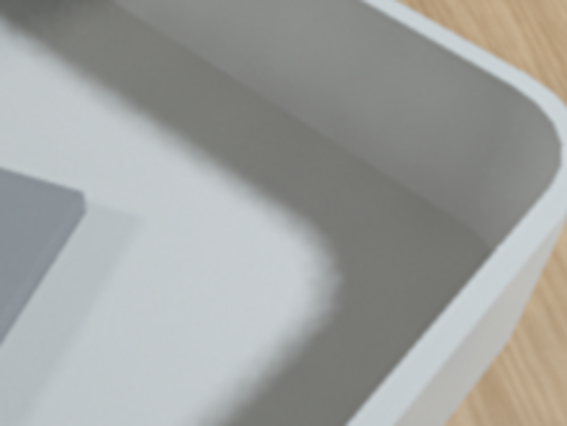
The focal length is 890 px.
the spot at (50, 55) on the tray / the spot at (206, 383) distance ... 10.7 cm
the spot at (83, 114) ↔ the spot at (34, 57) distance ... 2.5 cm
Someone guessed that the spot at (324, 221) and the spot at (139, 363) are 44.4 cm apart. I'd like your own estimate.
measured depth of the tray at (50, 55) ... 24.3 cm
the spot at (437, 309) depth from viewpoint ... 19.8 cm
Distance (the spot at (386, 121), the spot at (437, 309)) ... 4.7 cm
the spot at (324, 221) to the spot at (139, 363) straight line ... 5.5 cm
